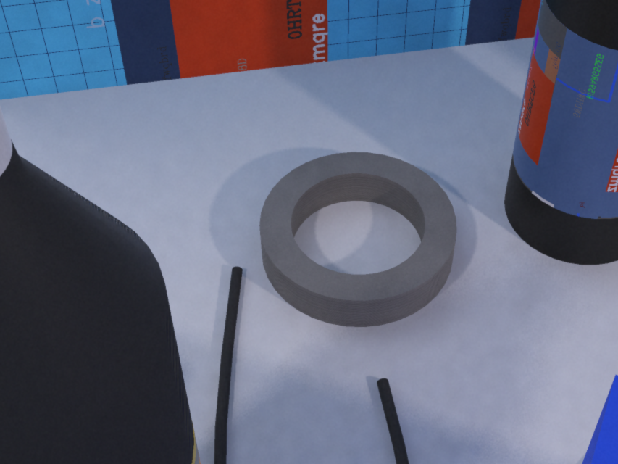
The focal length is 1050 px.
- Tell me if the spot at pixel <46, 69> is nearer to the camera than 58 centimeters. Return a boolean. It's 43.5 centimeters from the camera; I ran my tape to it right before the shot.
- true
